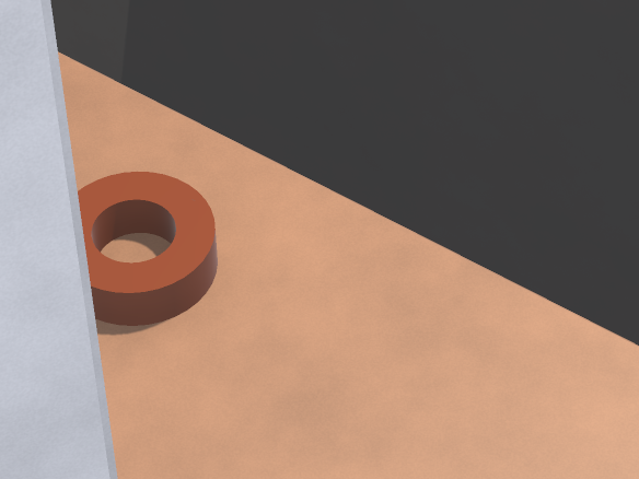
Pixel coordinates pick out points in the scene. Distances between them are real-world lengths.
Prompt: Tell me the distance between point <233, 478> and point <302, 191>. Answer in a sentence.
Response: I get 14 centimeters.

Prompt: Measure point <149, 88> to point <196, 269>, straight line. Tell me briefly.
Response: Straight line: 72.3 centimeters.

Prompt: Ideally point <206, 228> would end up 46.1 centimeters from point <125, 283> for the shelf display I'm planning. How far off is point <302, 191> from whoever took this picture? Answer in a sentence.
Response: Point <302, 191> sits about 90.7 centimeters away.

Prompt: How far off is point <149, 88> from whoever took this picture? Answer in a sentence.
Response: That's 156.8 centimeters.

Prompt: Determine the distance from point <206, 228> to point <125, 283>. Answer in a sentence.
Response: My estimate is 4 centimeters.

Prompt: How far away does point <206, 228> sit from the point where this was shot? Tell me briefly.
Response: 86.9 centimeters or so.

